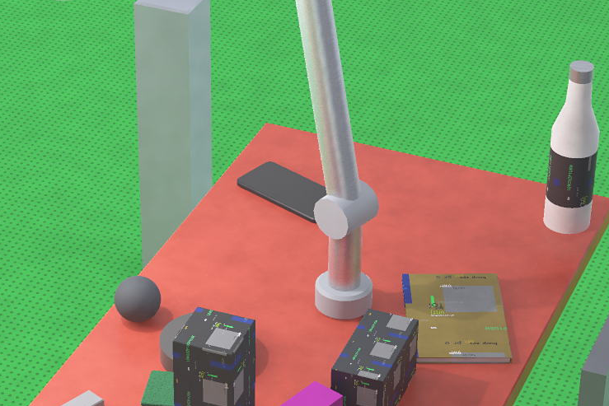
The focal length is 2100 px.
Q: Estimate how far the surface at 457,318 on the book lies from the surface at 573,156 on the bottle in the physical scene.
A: About 0.28 m.
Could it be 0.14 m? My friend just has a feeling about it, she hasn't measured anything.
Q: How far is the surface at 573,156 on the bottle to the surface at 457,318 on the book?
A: About 0.28 m.
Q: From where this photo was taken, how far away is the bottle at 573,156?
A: About 2.66 m.
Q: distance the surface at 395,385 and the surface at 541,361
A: About 1.58 m.
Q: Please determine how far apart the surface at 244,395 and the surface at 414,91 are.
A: About 2.58 m.
